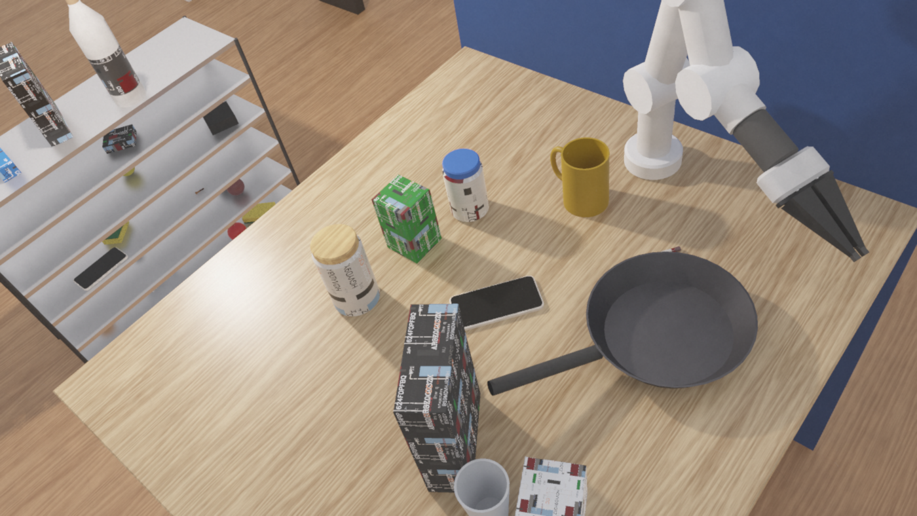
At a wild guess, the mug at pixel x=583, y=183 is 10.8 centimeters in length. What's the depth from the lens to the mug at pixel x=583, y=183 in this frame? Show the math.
True span ≈ 13.3 cm
Edge pixels: (580, 137), (580, 216)
Span in pixels = 216 - 137 = 79 px
Focal length ≈ 740 px
Depth = focal length · true span / span in pixels = 740 · 13.3 / 79 = 124.6 cm
